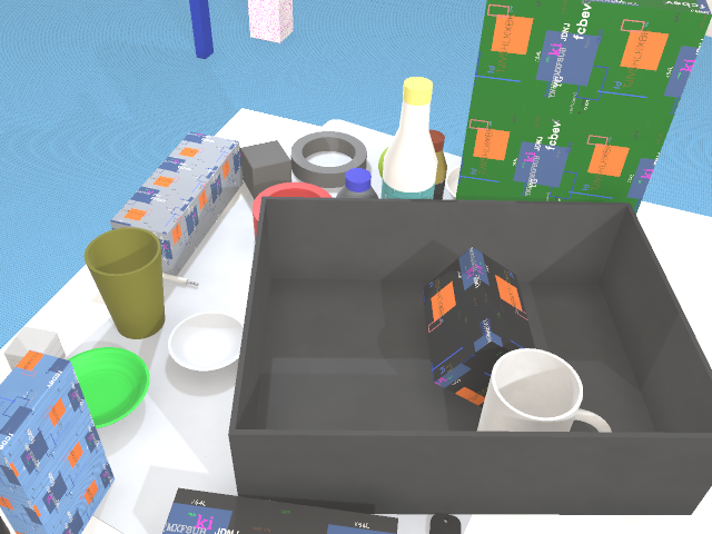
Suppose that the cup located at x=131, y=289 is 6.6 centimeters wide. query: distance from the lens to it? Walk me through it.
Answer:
True size = 6.6 cm (your figure)
Edge pixels: (101, 296), (162, 268)
Apparent size = √((162 - 101)² + (296 - 268)²) = 67 px
Focal length ≈ 710 px
Distance = focal length · true size / apparent size = 710 · 6.6 / 67 = 69.9 cm
